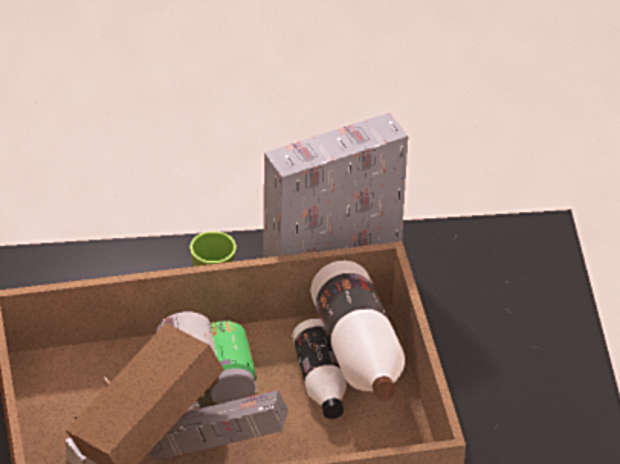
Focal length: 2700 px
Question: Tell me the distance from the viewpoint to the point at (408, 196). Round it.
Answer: 5.5 m.

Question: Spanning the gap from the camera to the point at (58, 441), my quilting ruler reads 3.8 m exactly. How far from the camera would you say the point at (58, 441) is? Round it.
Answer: 3.8 m.

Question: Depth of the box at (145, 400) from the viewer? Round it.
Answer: 3.6 m.

